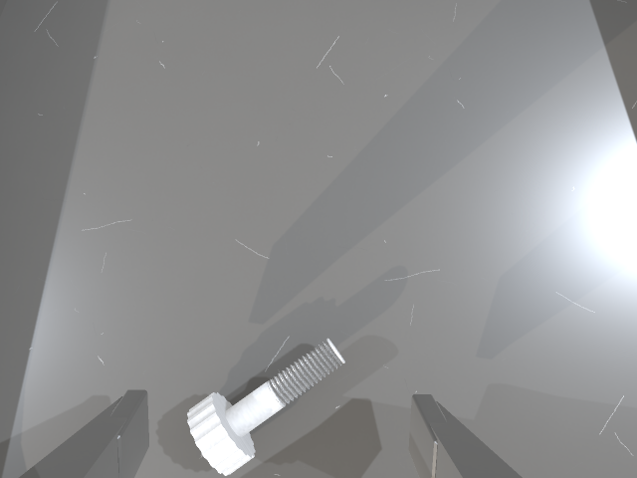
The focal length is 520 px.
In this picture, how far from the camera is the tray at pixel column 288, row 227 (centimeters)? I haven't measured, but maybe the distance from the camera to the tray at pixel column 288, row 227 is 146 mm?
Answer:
~14.9 cm
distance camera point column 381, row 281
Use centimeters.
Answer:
~14.6 cm
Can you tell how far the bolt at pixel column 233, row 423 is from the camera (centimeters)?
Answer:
~12.9 cm
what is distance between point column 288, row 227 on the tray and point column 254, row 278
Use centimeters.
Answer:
~1.7 cm
